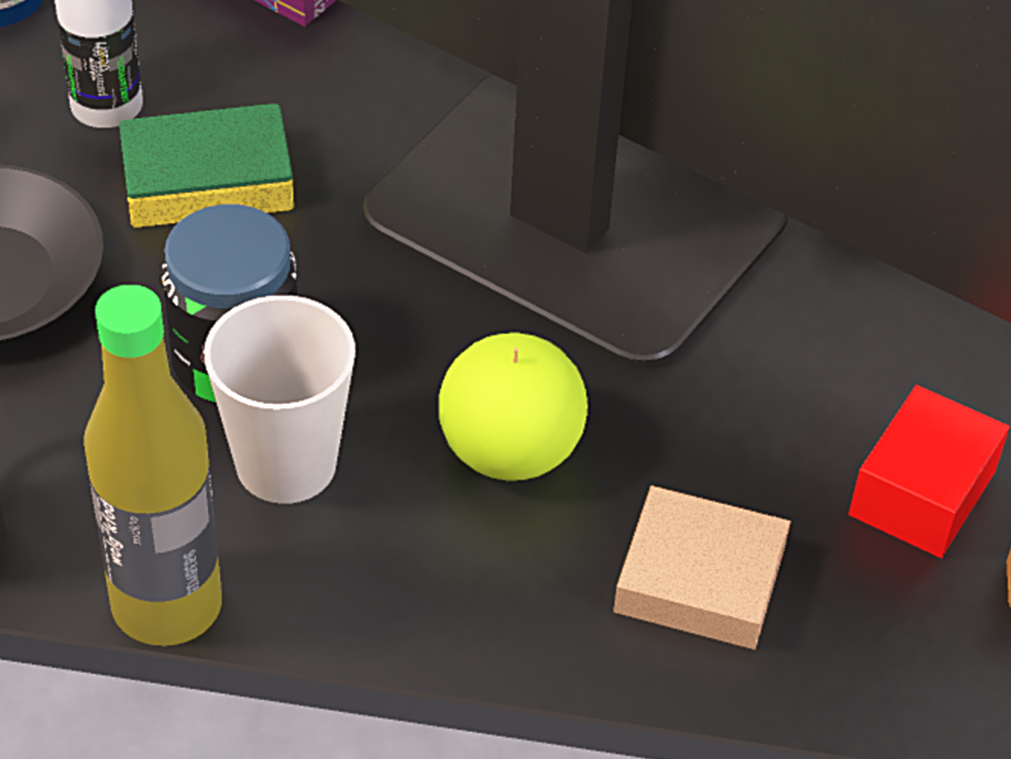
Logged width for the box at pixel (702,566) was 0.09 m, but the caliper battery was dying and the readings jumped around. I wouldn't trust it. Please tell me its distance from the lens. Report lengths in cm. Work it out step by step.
Real size: about 7.7 cm
Opposite edges: (630, 547), (772, 585)
Apparent size = sqrt((772 - 630)^2 + (585 - 547)^2) = 147 px
Focal length: about 2400 px
Distance = focal length * real size / apparent size = 2400 * 7.7 / 147 = 125.7 cm
